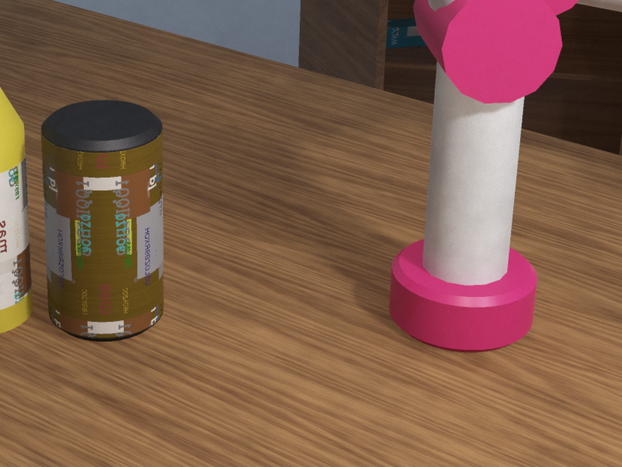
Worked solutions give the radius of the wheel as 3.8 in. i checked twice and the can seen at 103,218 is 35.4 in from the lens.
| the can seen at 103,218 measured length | 6.1 in. |
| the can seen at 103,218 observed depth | 35.4 in. |
